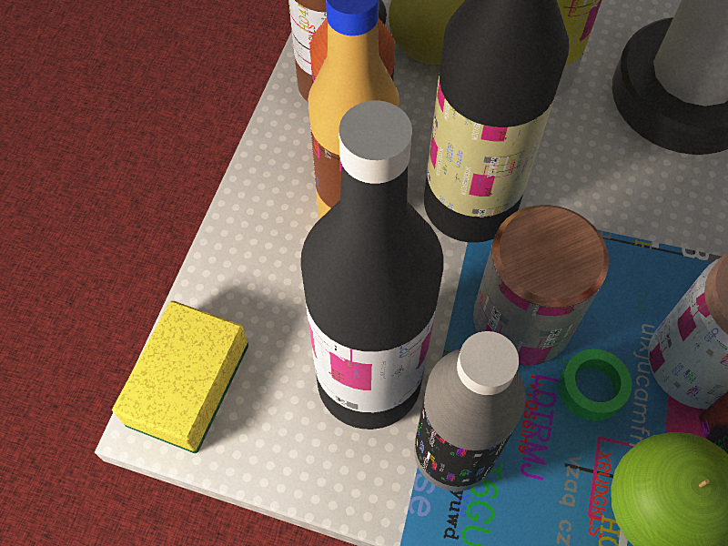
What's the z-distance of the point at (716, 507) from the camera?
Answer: about 49.8cm
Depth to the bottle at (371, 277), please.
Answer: about 41cm
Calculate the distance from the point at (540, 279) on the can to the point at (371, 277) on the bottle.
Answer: about 15.7cm
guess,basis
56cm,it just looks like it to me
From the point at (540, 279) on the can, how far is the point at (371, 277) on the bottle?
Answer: about 15.7cm
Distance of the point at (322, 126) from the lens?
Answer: about 54.5cm
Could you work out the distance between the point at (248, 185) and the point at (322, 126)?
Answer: about 16cm
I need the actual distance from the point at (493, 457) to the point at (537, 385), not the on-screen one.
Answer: about 11.3cm
